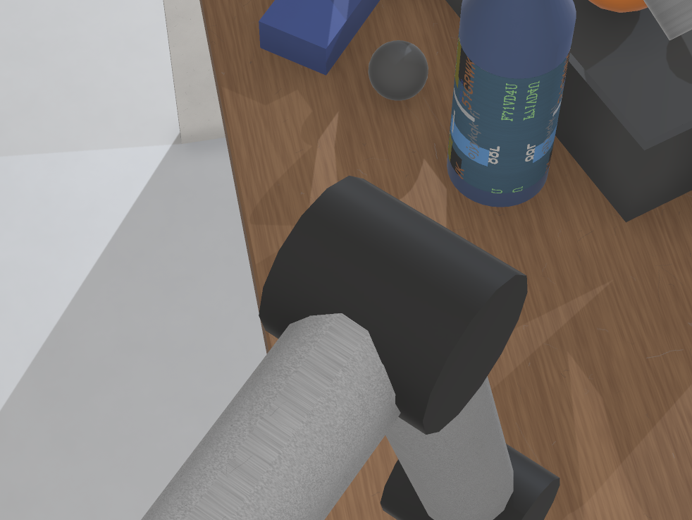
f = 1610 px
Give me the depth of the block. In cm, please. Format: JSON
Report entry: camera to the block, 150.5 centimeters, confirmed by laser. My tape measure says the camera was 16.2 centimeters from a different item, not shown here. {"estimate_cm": 150.5}
